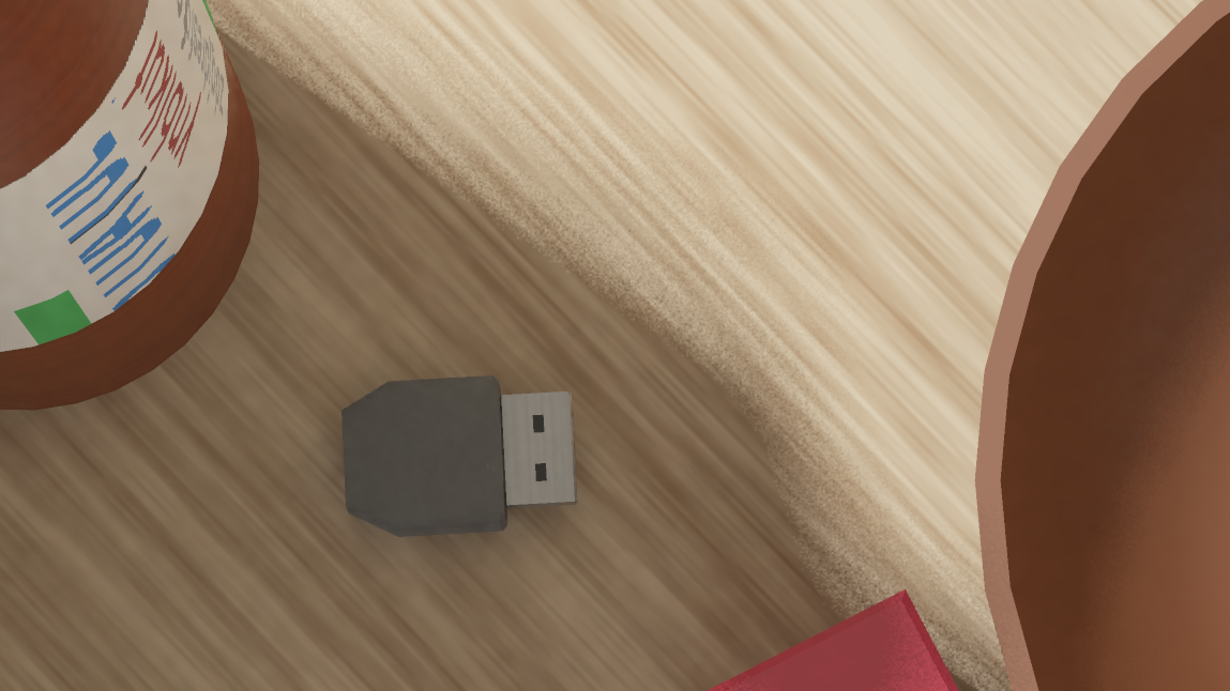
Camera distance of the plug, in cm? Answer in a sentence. That's 65 centimetres.
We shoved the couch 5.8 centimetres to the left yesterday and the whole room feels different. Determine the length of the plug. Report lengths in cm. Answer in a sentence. I'd put the plug at 3 centimetres.
